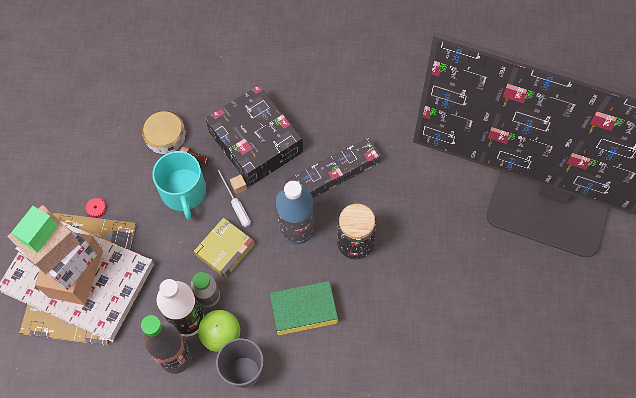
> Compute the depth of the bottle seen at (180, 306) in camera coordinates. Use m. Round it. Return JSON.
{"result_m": 1.4}
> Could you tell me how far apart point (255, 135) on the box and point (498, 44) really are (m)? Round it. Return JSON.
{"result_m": 0.6}
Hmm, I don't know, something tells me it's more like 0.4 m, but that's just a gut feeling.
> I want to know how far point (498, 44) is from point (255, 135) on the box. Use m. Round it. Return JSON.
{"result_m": 0.6}
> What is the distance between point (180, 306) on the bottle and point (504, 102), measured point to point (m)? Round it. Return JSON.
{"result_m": 0.6}
